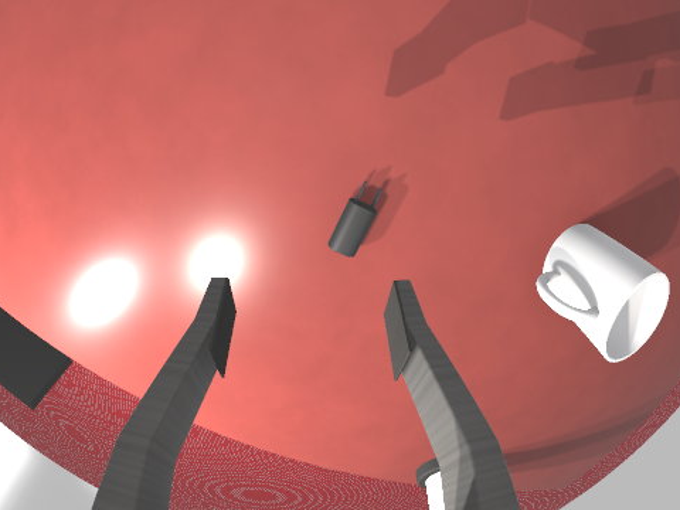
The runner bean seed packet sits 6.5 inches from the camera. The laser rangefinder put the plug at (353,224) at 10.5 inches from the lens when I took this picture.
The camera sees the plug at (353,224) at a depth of 10.5 inches.
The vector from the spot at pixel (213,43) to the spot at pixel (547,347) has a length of 20.1 inches.
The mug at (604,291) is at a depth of 8.5 inches.
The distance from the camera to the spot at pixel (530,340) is 14 inches.
